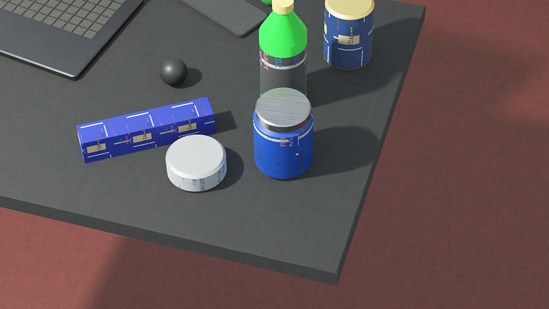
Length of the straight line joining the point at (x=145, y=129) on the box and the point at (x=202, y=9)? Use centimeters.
31
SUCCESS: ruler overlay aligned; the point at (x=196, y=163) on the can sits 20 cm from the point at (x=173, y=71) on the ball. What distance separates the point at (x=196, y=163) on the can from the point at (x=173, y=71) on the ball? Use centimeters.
20
